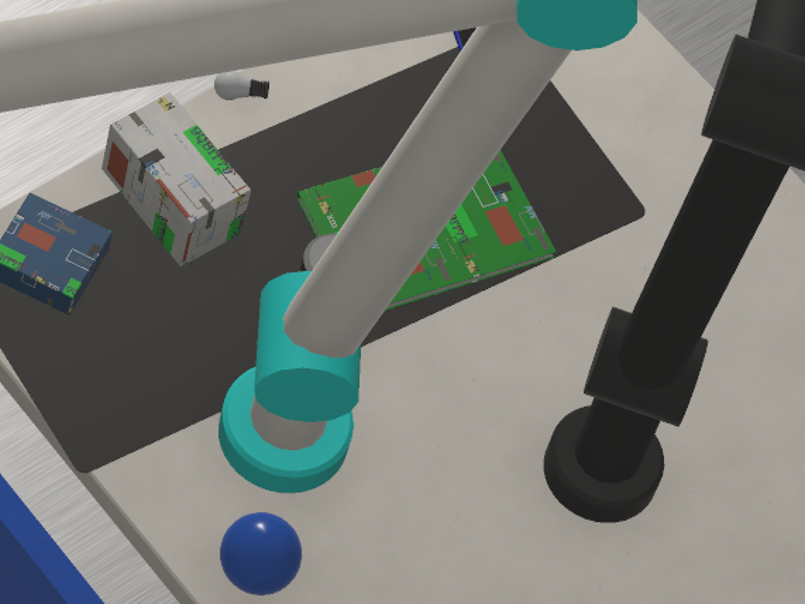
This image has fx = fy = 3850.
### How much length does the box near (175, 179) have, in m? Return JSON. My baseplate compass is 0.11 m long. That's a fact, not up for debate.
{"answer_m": 0.14}

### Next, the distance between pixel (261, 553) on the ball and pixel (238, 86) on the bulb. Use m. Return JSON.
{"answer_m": 0.48}

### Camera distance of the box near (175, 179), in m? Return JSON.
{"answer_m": 3.28}

